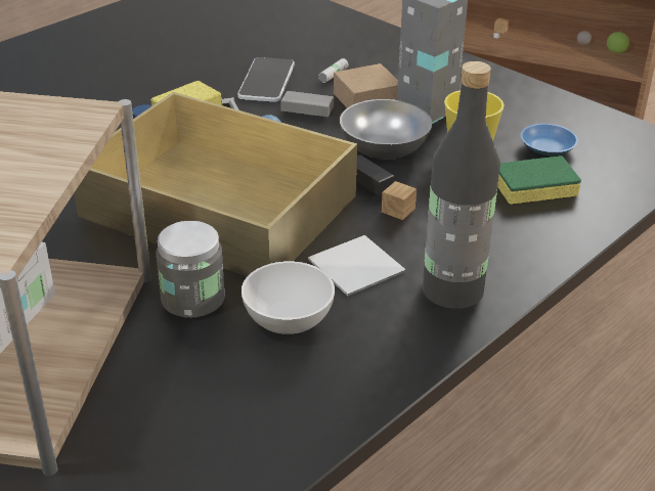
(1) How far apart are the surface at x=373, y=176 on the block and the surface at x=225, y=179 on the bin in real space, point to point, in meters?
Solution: approx 0.211 m
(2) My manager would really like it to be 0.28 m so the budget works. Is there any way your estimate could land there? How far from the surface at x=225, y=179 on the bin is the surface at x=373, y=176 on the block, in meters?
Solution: Just about 0.211 m.
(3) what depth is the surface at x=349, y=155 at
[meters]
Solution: Roughly 1.365 m from the viewpoint.
